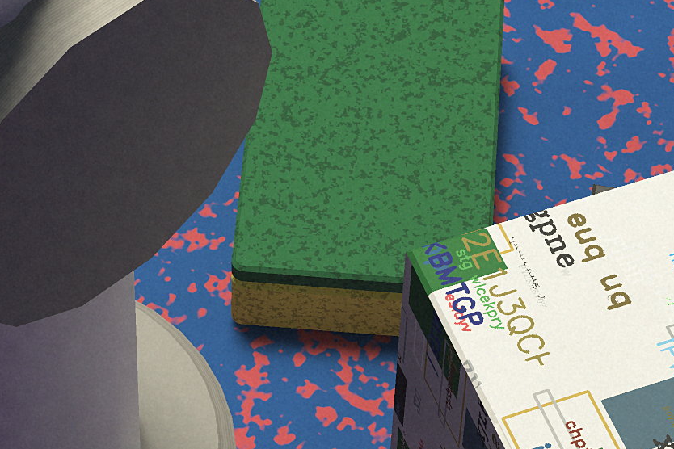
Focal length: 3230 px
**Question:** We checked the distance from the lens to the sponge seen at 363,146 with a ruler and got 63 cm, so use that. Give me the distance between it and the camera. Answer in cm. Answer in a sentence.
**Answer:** The z-distance from the camera to the sponge seen at 363,146 is 63 cm.

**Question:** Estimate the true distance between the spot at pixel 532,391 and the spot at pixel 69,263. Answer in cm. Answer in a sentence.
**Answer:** Between the spot at pixel 532,391 and the spot at pixel 69,263, the distance is 8.9 cm.

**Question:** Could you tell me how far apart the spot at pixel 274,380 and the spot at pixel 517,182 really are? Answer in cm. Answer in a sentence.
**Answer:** In the real scene, the spot at pixel 274,380 and the spot at pixel 517,182 are separated by 6.9 cm, point to point.

